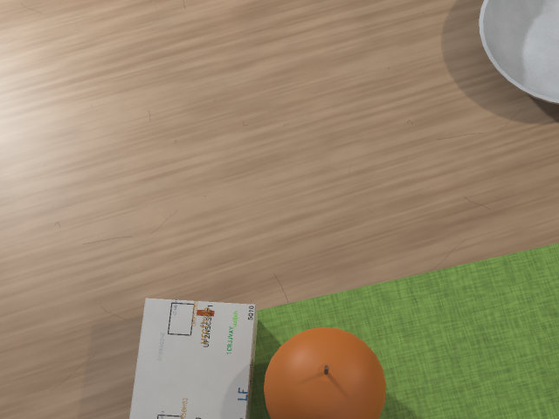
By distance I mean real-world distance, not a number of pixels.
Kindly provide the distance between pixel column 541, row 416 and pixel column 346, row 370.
0.145 m

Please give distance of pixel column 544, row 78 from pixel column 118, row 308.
0.355 m

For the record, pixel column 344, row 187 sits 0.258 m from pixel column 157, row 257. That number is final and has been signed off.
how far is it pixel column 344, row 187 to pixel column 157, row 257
0.258 m

